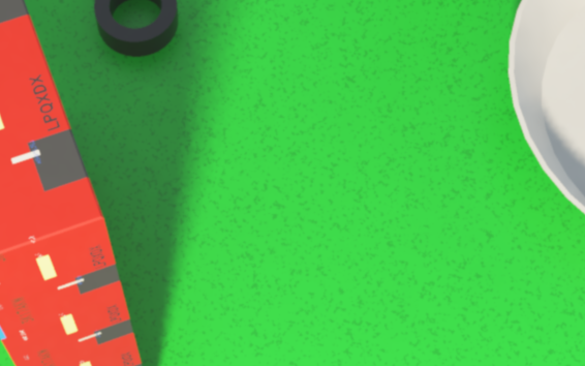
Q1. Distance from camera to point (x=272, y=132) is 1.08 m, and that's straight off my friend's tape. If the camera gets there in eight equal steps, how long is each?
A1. It works out to 0.135 m.

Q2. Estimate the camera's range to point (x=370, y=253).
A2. The range from the camera to point (x=370, y=253) is 1.044 m.

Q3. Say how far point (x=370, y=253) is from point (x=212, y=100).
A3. The straight-line distance between point (x=370, y=253) and point (x=212, y=100) is 0.173 m.

